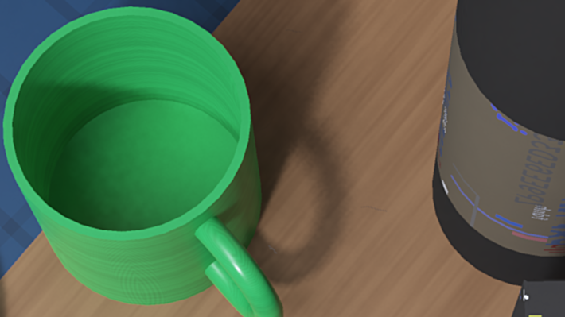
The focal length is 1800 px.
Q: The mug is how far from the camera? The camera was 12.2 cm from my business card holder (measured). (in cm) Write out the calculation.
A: Real span ≈ 8.0 cm
Edge pixels: (24, 196), (256, 158)
Span in pixels = sqrt((256 - 24)^2 + (196 - 158)^2) = 235 px
Distance = focal length * real span / span in pixels = 1800 * 8.0 / 235 = 61.3 cm
